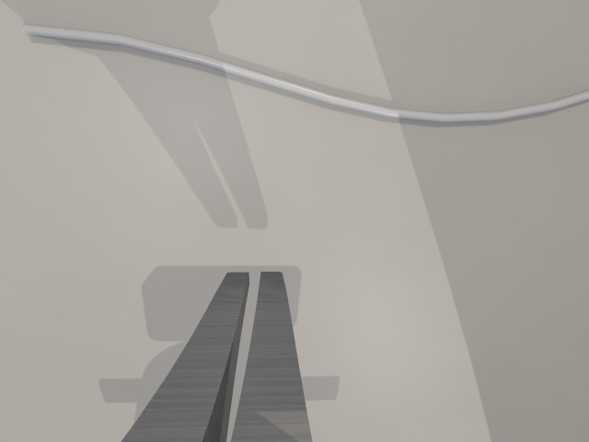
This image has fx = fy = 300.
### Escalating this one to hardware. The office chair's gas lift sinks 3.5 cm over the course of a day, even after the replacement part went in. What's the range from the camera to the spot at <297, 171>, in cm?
About 10.3 centimetres

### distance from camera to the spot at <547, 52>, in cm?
About 8.9 centimetres

